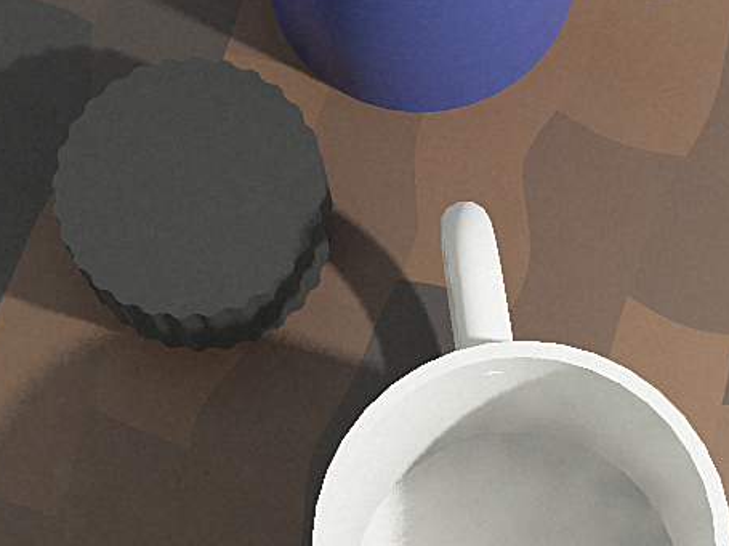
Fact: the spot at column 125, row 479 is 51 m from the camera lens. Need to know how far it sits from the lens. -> About 50.6 cm, going by the photo. Is 51 m a typo?
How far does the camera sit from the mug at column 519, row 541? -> Roughly 49.4 cm.
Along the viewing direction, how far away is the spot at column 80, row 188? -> Roughly 49 cm.
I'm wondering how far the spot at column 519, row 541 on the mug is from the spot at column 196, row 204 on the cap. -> Roughly 9.9 cm.
